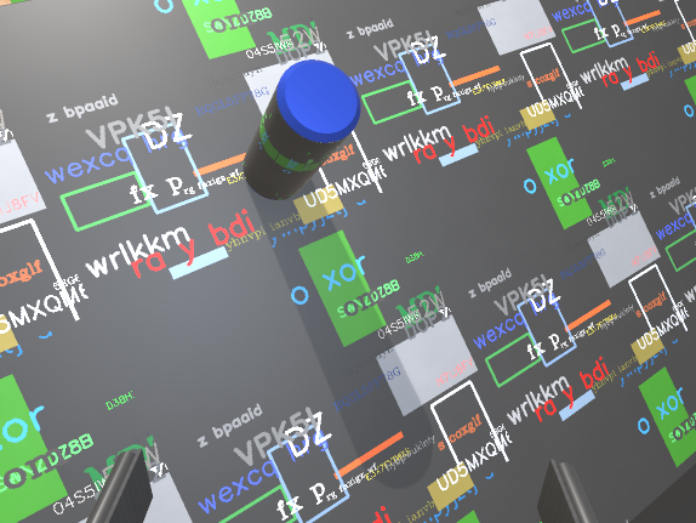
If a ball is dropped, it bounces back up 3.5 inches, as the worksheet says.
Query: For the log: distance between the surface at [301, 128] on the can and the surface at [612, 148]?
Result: 16.2 inches
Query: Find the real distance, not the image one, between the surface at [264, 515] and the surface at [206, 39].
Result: 14.9 inches
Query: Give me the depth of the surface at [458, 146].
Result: 20.2 inches
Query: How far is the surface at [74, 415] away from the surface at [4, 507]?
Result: 2.6 inches
